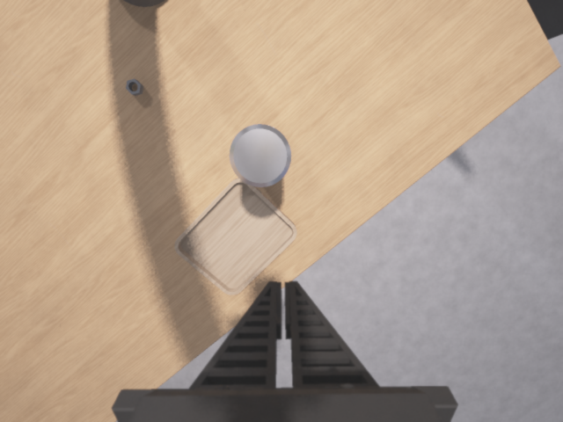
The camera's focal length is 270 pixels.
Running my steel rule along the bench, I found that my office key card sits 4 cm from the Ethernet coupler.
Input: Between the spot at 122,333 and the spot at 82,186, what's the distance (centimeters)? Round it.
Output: about 22 cm
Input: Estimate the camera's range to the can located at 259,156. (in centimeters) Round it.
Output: about 23 cm
